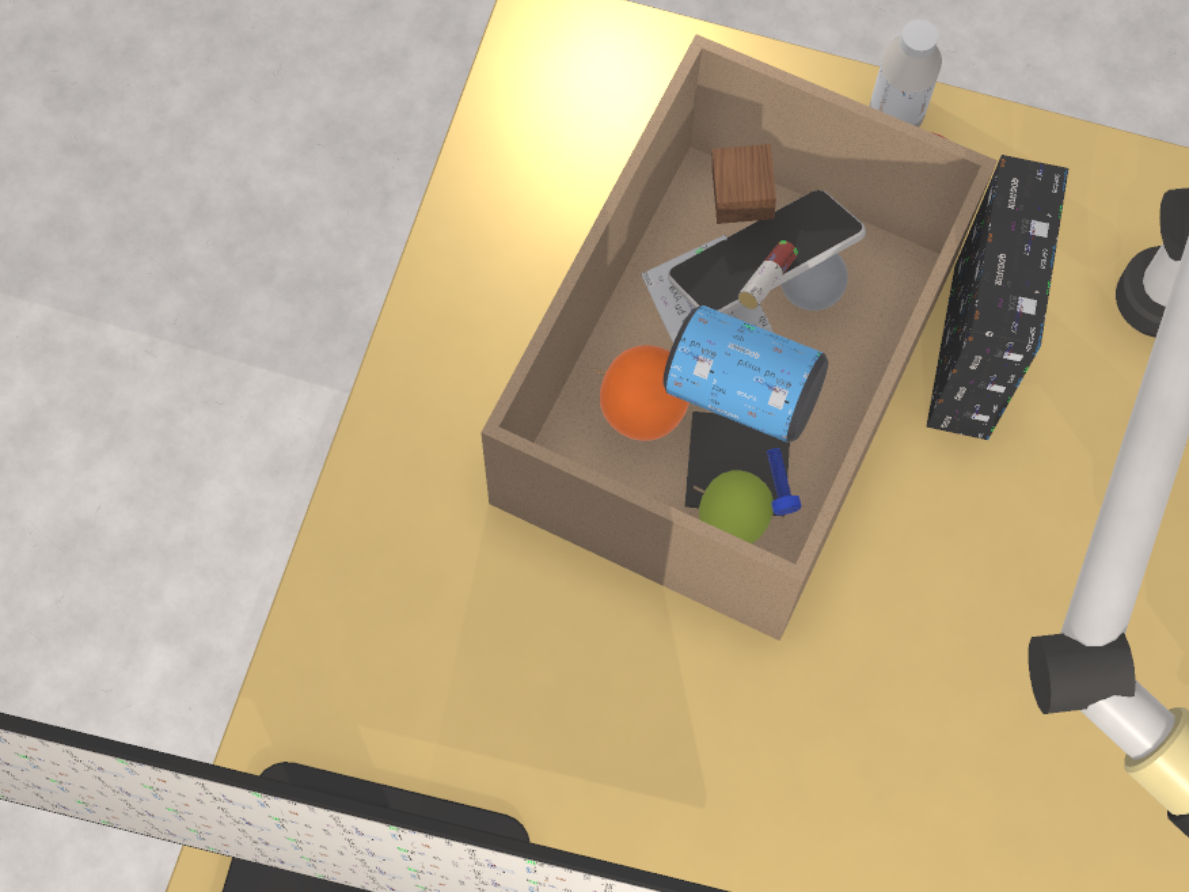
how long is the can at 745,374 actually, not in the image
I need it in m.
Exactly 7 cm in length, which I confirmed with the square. 0.07
